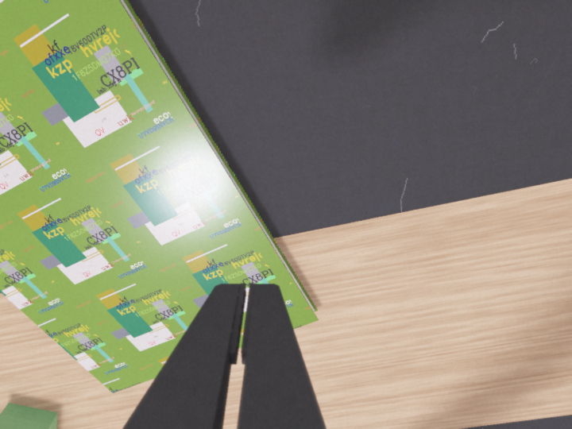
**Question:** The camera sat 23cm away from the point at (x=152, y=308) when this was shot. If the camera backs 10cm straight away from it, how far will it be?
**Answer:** That comes to 33cm.

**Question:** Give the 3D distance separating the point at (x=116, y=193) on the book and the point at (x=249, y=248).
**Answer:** I get 7.4cm.

